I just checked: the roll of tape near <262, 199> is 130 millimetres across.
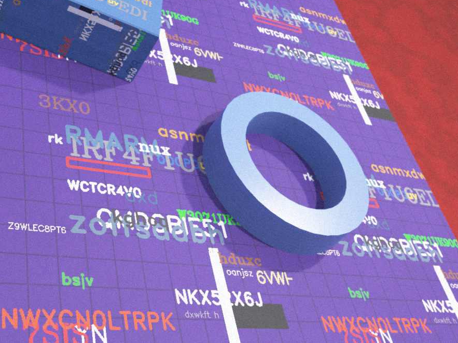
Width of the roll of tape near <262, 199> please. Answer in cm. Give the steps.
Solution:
True size = 13.0 cm (given)
No estimate is needed, so the answer is 13.0 cm.
